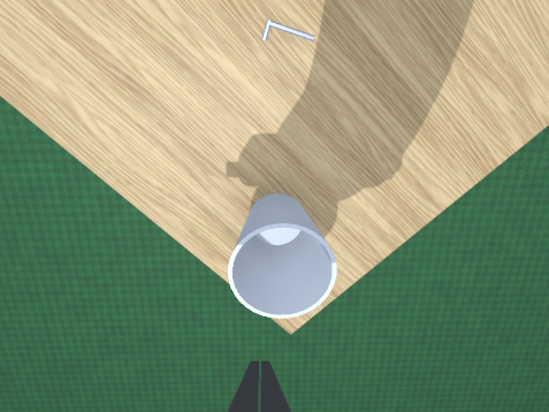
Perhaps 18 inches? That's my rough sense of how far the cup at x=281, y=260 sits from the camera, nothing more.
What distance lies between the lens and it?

approx. 13 inches

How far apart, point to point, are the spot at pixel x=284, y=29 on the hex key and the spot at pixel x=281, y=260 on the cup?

approx. 7 inches

